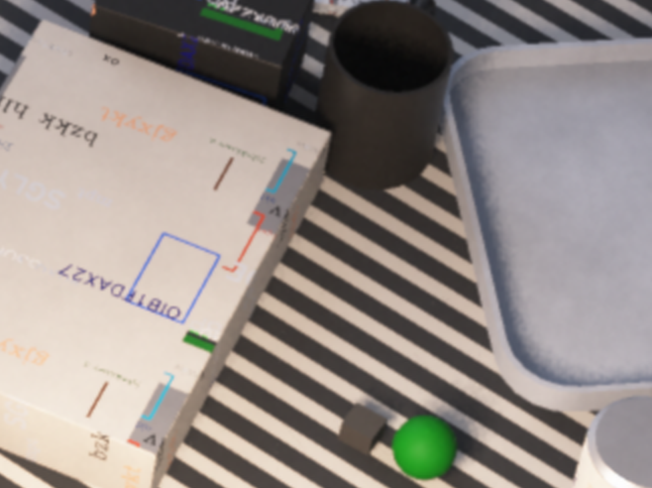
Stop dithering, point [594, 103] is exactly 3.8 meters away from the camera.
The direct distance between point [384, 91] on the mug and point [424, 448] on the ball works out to 0.3 meters.
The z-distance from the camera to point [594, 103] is 3.8 meters.
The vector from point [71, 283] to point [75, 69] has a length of 0.2 meters.
